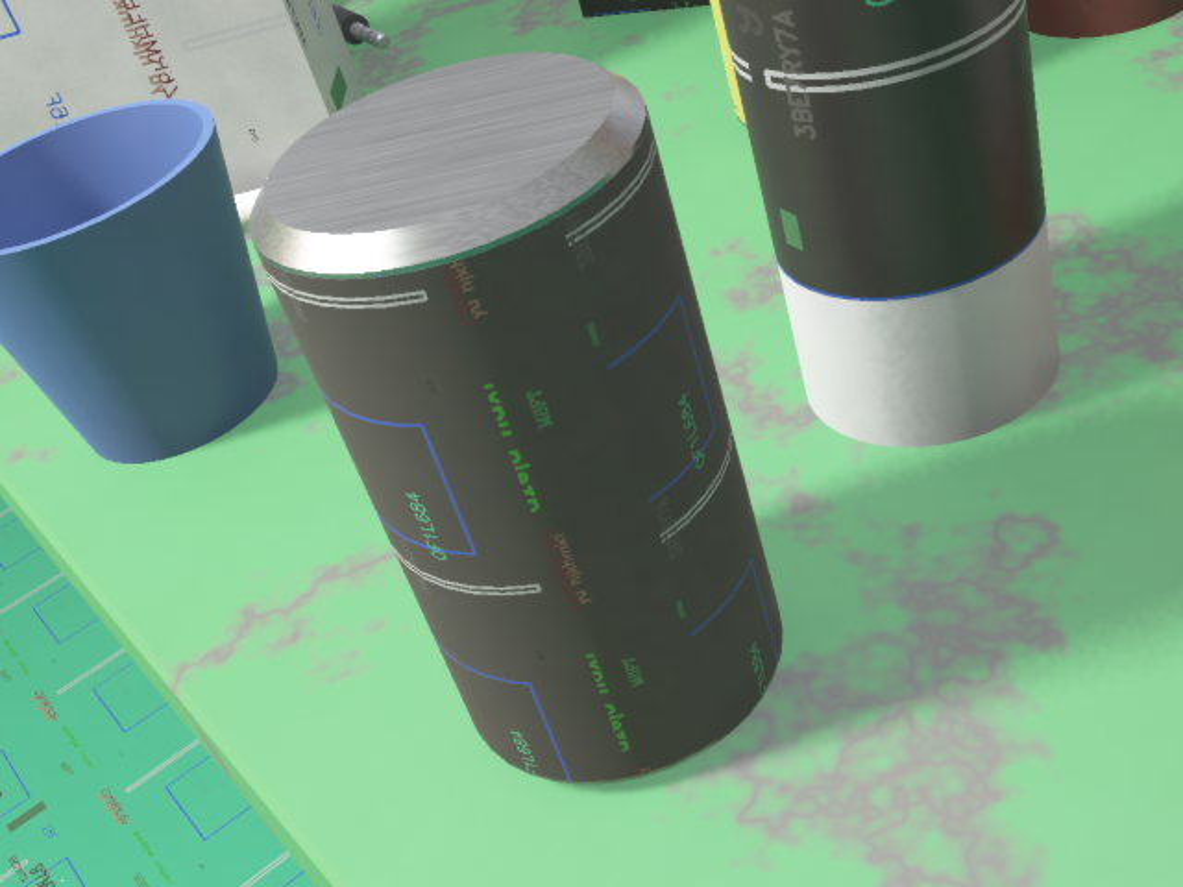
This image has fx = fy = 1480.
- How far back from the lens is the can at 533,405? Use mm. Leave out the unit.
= 225
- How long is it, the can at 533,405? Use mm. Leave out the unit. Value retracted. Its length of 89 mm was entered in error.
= 132
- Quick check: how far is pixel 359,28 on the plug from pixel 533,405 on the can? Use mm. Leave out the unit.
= 459
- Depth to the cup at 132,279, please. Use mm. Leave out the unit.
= 378
